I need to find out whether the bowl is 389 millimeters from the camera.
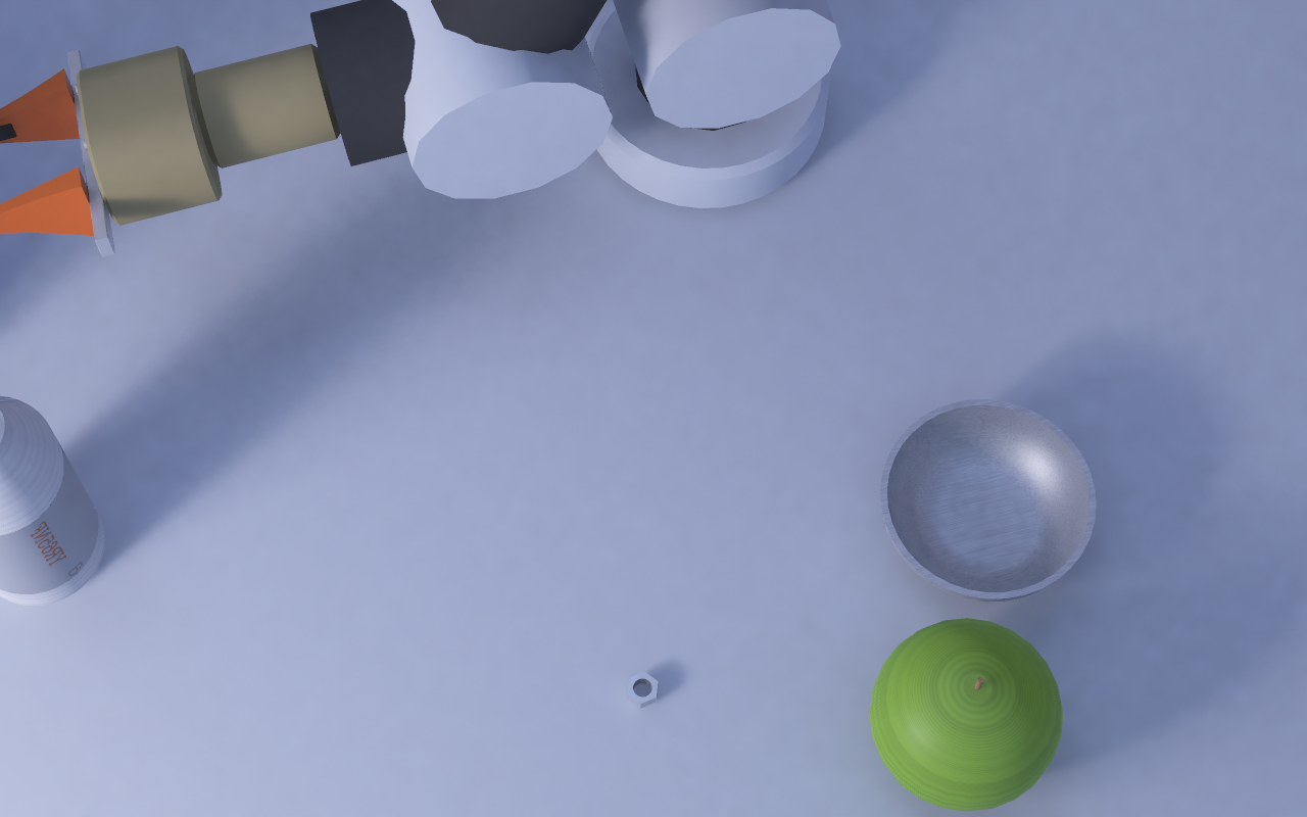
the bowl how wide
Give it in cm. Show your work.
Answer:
Distance ≈ 105.3 cm
Edges: (881, 500), (1095, 500)
Size in pixels = 1095 - 881 = 214 px
Focal length ≈ 2370 px
True size = distance × size in pixels / focal length = 105.3 × 214 / 2370 = 9.5 cm
